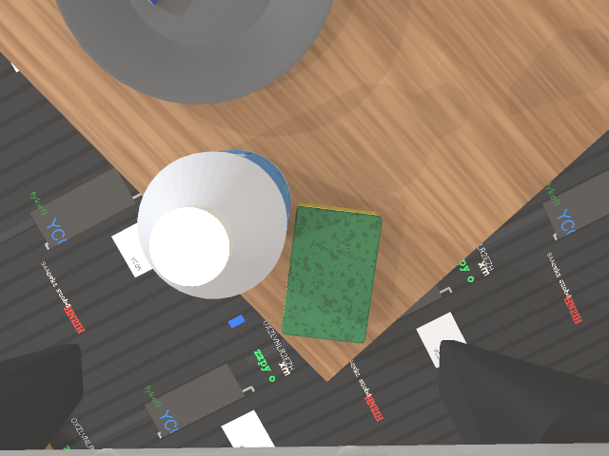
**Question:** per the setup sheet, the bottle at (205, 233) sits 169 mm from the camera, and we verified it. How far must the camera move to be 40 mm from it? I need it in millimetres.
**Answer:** 129 mm

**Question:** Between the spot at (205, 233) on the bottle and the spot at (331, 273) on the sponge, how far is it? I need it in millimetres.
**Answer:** 133 mm

